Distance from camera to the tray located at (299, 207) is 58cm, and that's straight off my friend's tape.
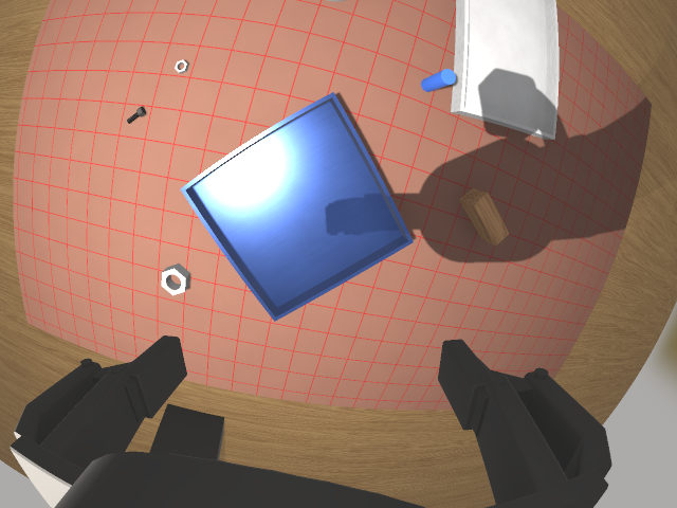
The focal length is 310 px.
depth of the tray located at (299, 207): 58cm
